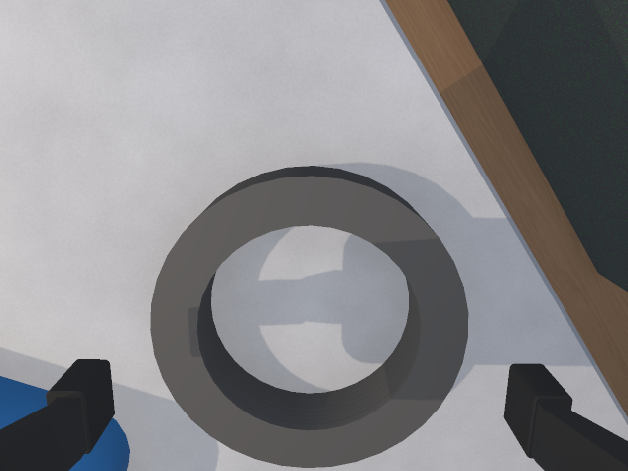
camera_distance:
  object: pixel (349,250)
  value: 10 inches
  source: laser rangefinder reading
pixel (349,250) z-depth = 10 inches.
